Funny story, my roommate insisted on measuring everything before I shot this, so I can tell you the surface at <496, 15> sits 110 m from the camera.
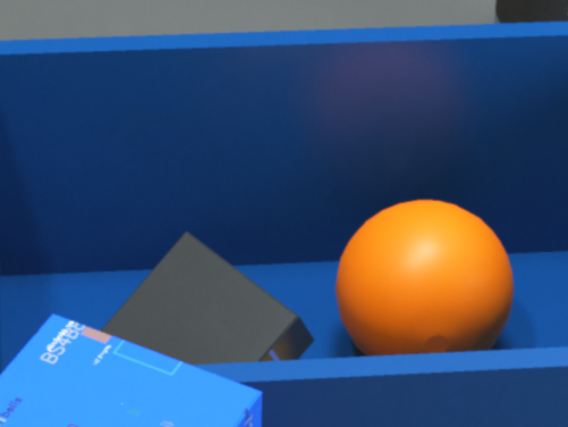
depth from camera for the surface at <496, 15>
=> I think there's been a mix-up: it looks like 108.7 centimetres, not 110 m.
